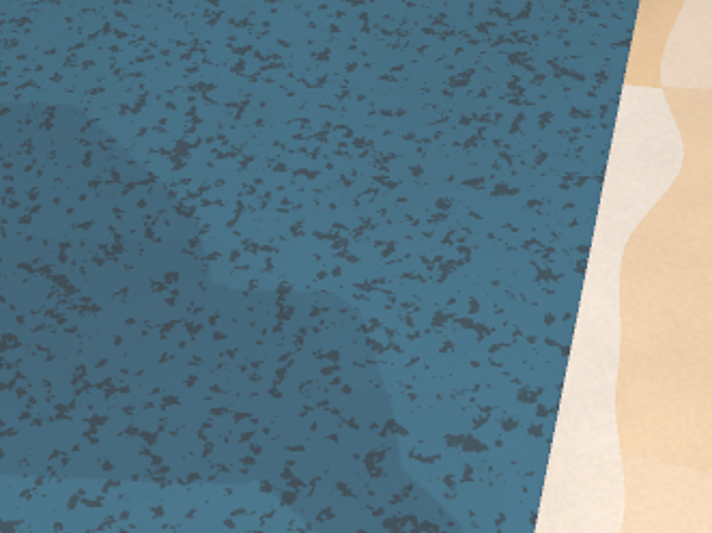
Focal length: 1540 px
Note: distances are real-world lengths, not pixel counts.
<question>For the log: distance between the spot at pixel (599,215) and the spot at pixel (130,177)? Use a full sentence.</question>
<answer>Measured point to point, the spot at pixel (599,215) and the spot at pixel (130,177) are 76 mm apart.</answer>
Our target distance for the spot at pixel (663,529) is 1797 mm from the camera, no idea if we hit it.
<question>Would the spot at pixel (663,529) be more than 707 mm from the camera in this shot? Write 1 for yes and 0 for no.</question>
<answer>0</answer>
